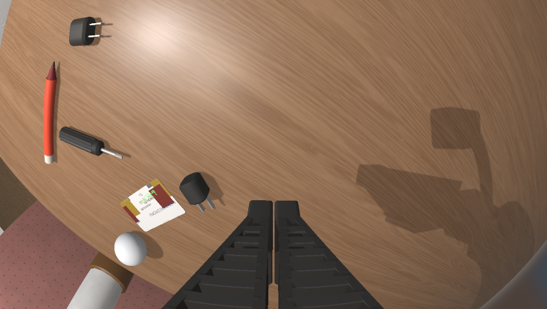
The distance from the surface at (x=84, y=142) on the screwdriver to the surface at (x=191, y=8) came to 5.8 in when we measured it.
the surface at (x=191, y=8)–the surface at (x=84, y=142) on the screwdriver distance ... 5.8 in
